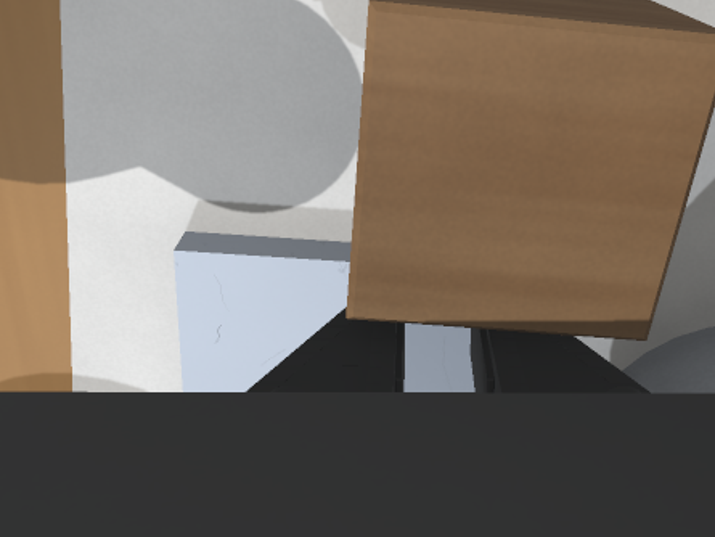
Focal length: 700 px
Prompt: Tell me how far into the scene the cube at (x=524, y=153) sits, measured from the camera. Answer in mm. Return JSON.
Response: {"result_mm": 86}

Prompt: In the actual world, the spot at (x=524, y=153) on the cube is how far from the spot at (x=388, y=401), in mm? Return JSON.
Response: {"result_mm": 39}

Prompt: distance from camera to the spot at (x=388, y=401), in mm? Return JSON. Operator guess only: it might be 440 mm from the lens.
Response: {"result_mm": 64}

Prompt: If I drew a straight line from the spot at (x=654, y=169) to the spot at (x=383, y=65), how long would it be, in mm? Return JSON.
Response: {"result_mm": 37}

